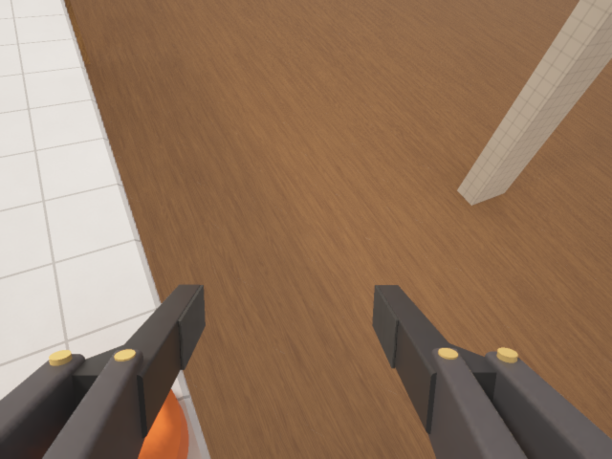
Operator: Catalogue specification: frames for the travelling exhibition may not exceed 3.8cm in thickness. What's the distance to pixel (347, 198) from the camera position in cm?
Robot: Approximately 130.9cm
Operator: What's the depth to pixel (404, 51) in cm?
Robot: Approximately 203.7cm
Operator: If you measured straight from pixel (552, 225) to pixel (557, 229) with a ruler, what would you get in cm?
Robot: Approximately 2.4cm
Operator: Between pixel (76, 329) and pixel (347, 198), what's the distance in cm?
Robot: Approximately 119.4cm
